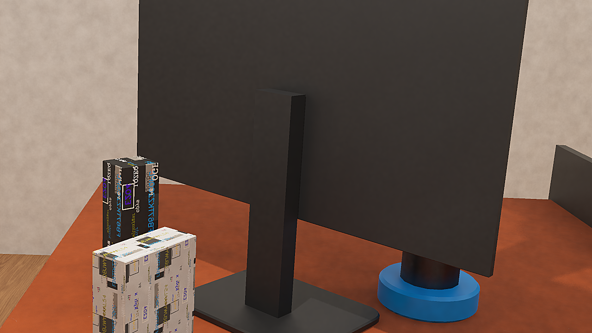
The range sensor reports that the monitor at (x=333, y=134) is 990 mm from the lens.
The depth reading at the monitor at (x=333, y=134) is 990 mm.
